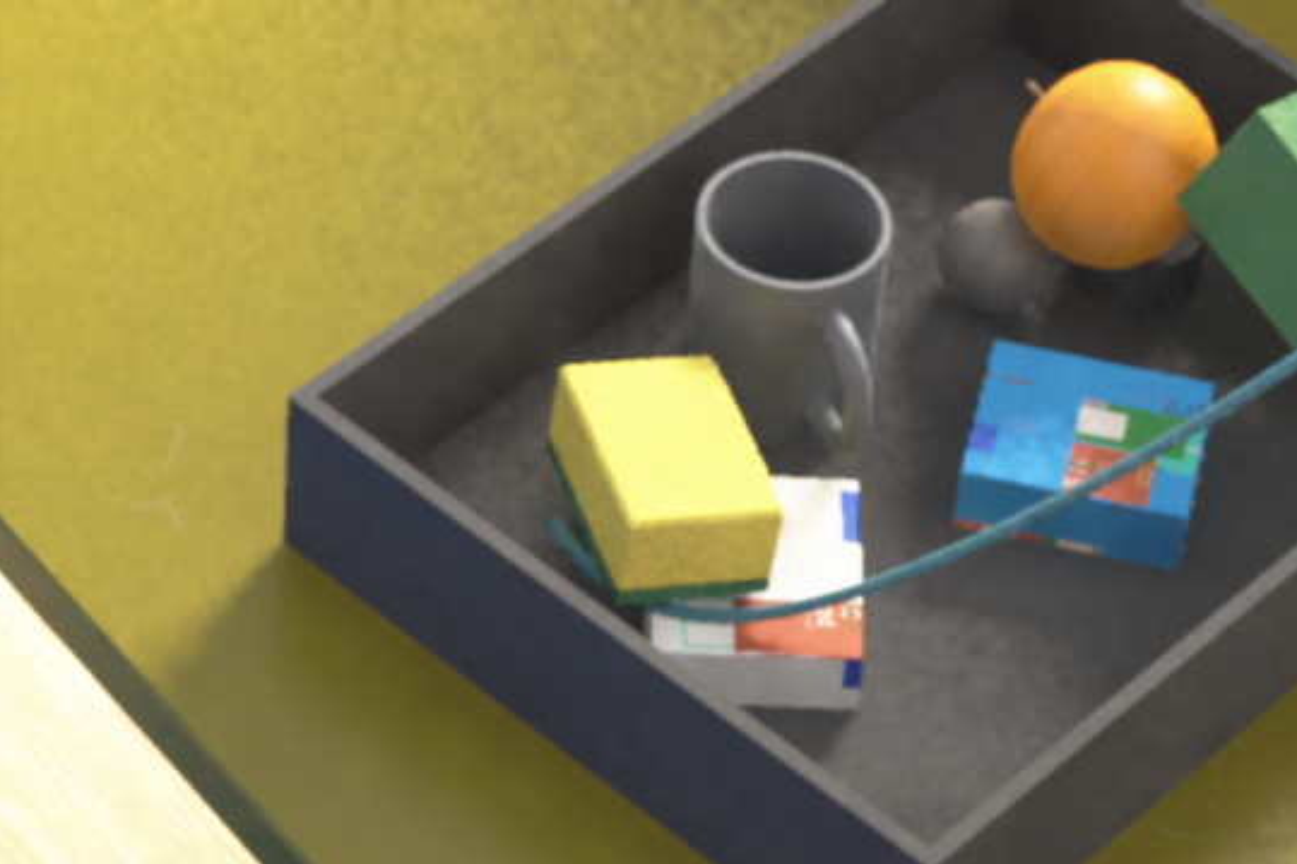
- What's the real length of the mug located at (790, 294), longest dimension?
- 0.11 metres, roughly.
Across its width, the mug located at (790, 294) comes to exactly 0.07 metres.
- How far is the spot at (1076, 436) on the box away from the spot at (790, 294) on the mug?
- Straight line: 0.12 metres.
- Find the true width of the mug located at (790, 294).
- According to the information above, 0.07 metres.
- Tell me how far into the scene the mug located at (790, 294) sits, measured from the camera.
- 2.22 metres.
